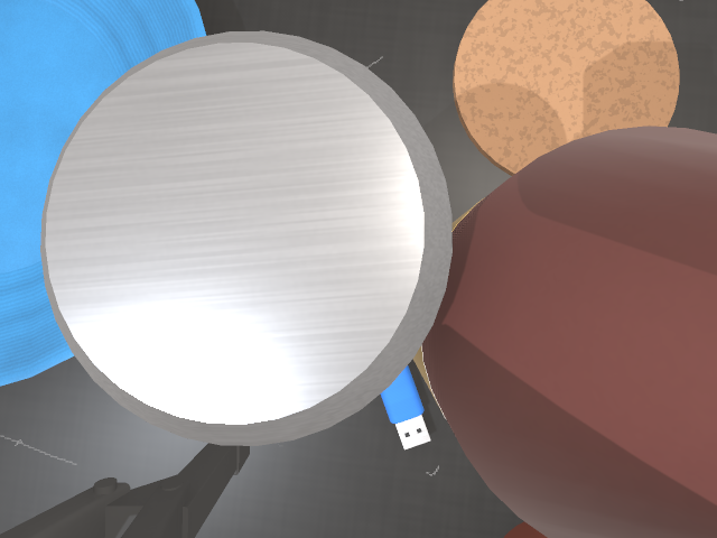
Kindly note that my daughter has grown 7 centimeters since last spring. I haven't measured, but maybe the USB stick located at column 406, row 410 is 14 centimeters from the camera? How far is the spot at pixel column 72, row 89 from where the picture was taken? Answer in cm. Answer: The spot at pixel column 72, row 89 sits about 18.5 centimeters away.
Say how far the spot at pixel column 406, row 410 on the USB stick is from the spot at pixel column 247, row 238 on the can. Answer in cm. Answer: Straight line: 14.1 centimeters.
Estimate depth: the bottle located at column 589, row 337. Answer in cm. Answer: Approximately 3.8 centimeters.
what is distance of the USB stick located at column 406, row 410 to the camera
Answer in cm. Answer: The camera is 16.9 centimeters from the USB stick located at column 406, row 410.
